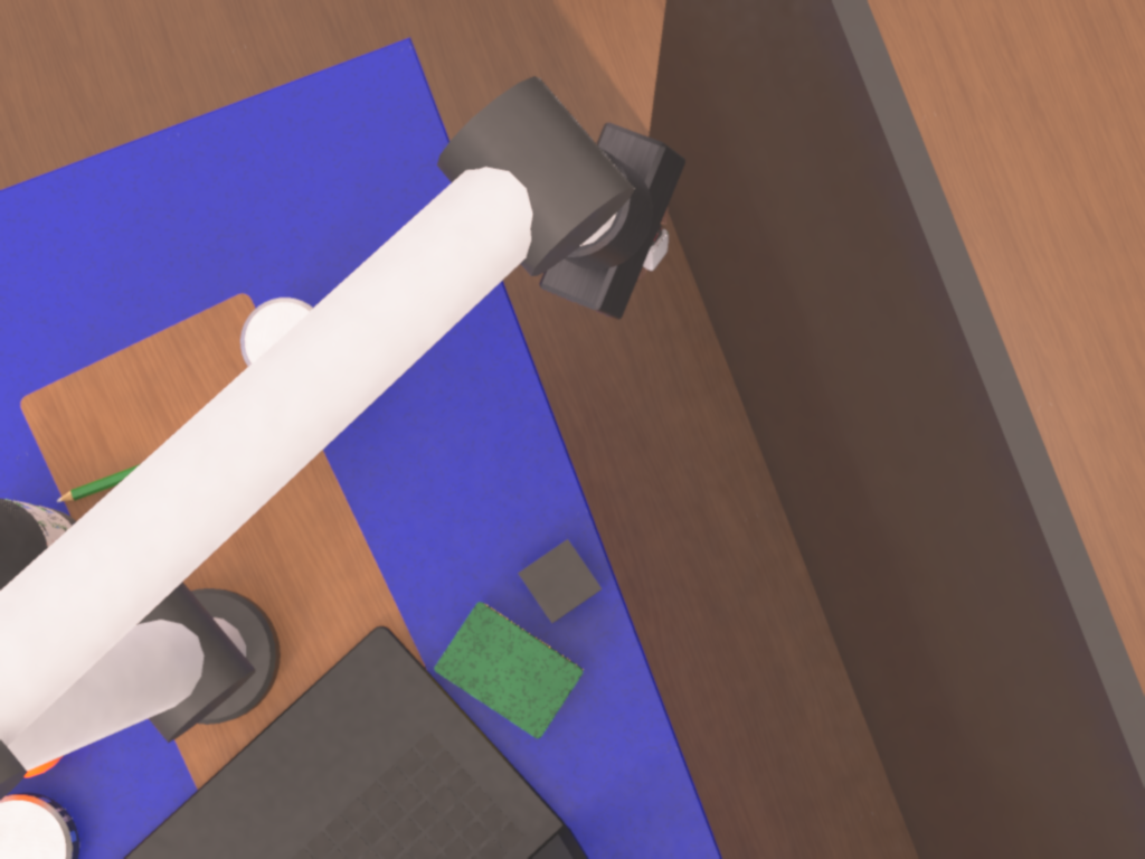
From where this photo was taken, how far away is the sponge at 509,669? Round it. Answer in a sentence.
The depth is 1.7 m.

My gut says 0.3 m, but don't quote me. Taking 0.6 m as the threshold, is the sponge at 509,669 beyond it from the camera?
yes

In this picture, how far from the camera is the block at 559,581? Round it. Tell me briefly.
Maybe 1.7 m.

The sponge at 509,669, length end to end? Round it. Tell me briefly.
around 0.1 m

